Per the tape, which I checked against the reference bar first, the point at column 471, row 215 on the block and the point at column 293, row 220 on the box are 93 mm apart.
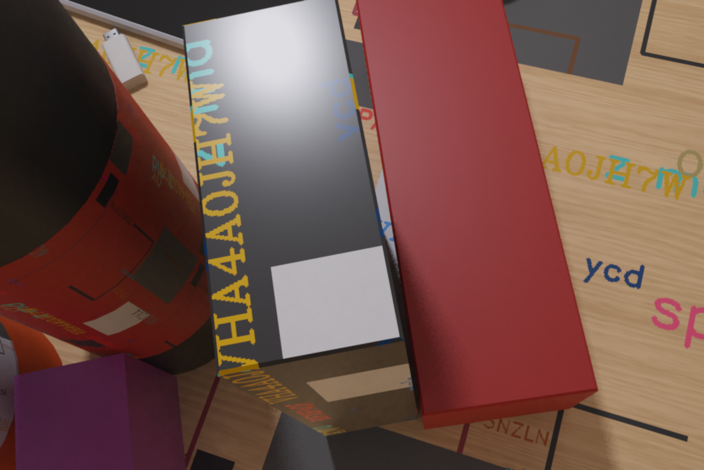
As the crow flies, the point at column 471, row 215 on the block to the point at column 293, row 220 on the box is 93 mm.
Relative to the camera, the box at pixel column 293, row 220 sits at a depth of 118 mm.
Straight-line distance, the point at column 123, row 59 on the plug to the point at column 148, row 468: 155 mm.
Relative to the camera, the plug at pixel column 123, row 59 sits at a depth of 275 mm.
